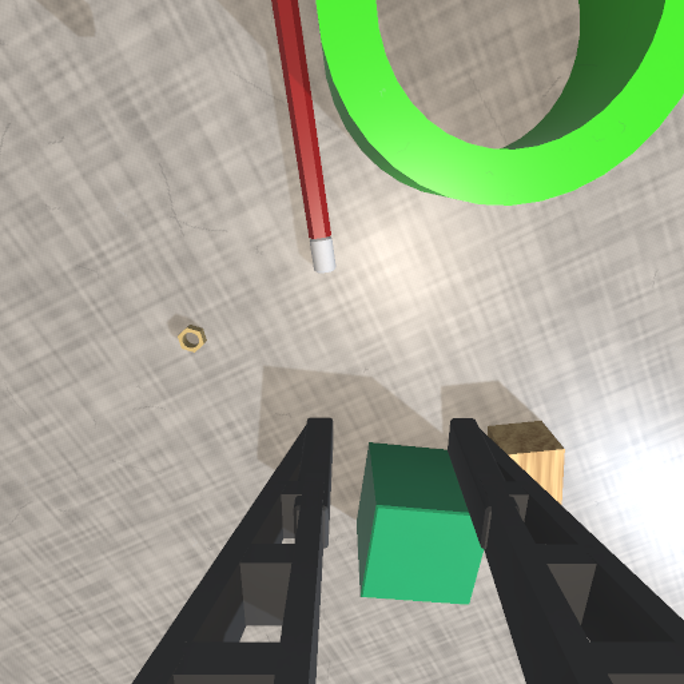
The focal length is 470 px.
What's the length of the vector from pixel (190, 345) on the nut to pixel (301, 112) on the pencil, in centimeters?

roughly 10.2 cm

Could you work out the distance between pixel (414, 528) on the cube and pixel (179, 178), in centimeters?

roughly 16 cm

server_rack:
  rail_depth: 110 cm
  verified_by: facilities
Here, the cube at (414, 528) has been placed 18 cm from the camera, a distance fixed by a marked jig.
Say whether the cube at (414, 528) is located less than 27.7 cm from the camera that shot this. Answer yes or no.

yes

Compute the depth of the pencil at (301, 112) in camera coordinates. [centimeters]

roughly 16.5 cm

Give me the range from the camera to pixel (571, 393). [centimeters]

roughly 21.2 cm

